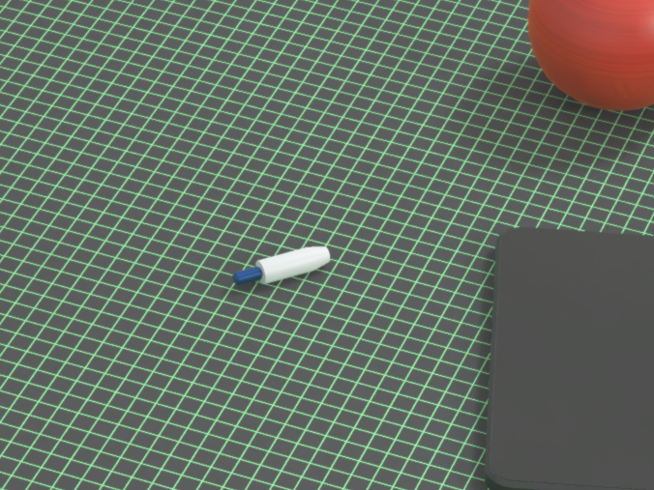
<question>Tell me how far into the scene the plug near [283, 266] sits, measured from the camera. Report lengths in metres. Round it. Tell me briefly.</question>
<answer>In camera coordinates, the plug near [283, 266] has a depth of 1.3 meters.</answer>
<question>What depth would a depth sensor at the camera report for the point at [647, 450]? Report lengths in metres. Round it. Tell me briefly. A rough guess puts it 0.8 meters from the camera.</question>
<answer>The distance from the camera to the point at [647, 450] is 1.2 meters.</answer>
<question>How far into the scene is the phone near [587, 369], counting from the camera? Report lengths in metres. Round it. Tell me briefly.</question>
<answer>Along the camera's viewing axis, the phone near [587, 369] is 1.3 meters out.</answer>
